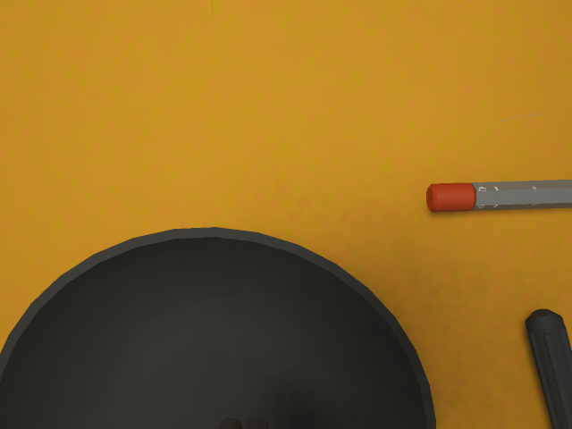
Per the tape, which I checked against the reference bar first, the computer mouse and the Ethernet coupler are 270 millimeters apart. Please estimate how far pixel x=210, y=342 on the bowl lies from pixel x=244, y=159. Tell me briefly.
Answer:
Estimated: 68 millimeters.
